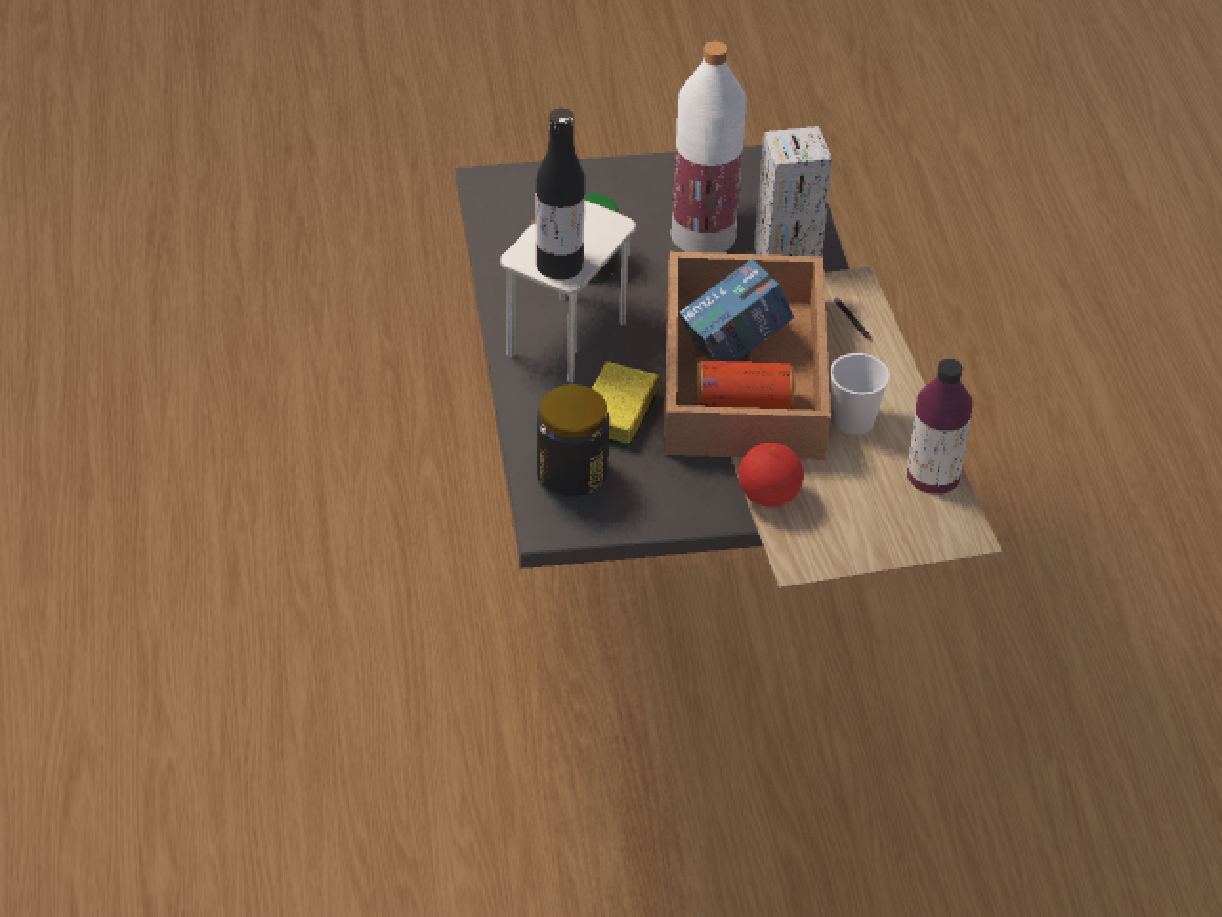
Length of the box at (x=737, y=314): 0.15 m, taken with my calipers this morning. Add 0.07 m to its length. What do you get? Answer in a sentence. That would be 0.22 m.
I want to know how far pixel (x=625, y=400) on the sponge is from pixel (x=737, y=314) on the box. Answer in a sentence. As the crow flies, pixel (x=625, y=400) on the sponge to pixel (x=737, y=314) on the box is 0.21 m.
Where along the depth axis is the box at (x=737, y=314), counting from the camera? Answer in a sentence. The box at (x=737, y=314) sits 3.8 m from the camera.
